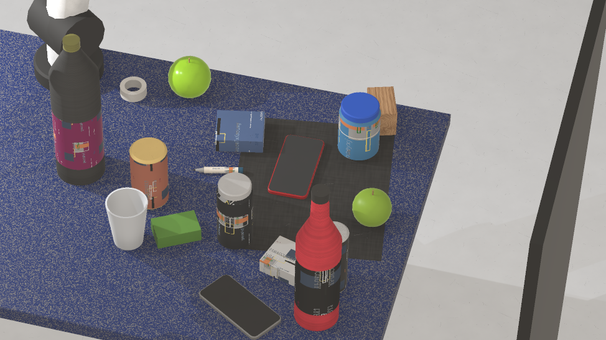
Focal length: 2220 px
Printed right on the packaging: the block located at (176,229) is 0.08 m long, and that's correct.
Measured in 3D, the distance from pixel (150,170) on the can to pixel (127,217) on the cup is 0.11 m.
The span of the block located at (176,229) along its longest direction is 0.08 m.
